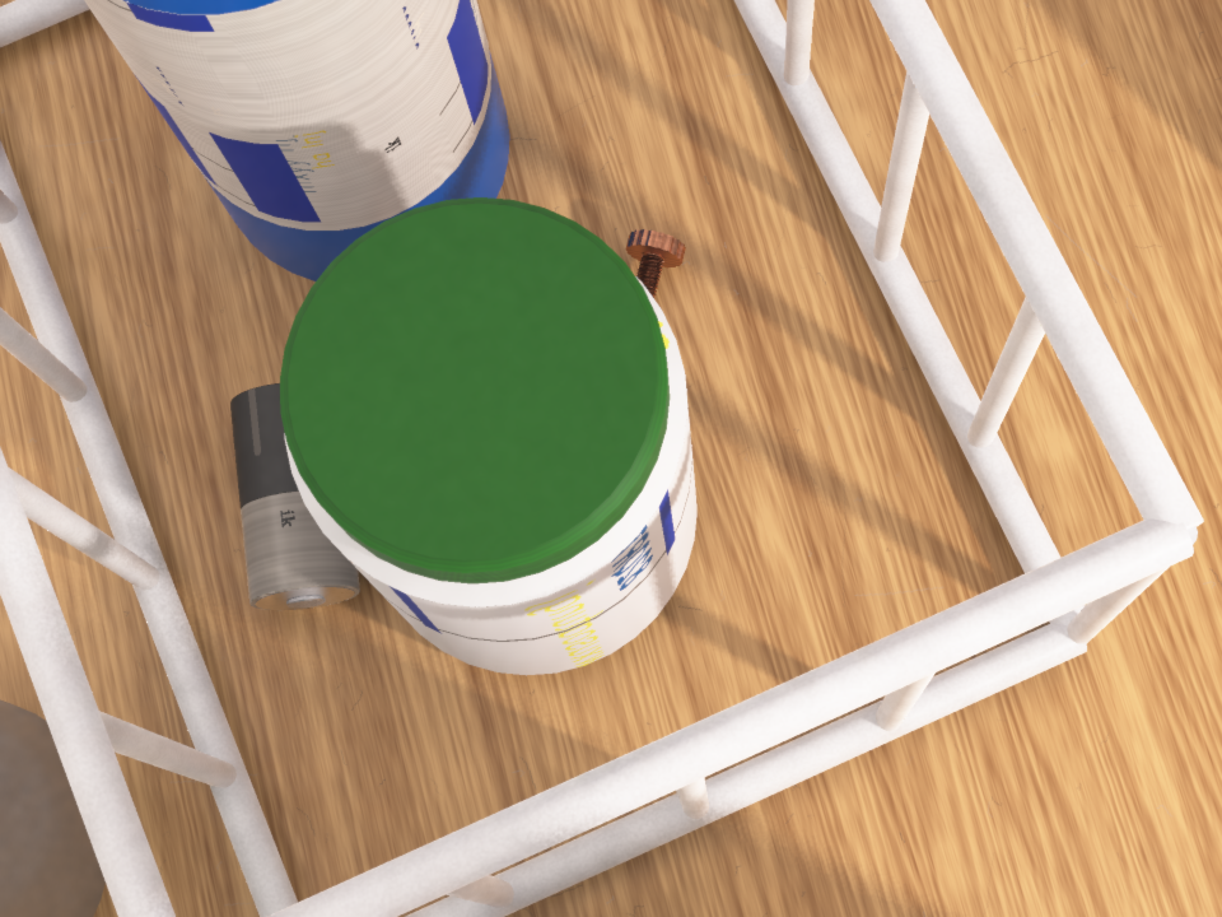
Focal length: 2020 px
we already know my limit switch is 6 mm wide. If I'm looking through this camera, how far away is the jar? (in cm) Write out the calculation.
Real size ~ 7.7 cm
Opposite edges: (358, 569), (647, 292)
Size in the image = sqrt((647 - 358)**2 + (569 - 292)**2) = 400 px
Depth = focal length * real size / size in the image = 2020 * 7.7 / 400 = 38.9 cm
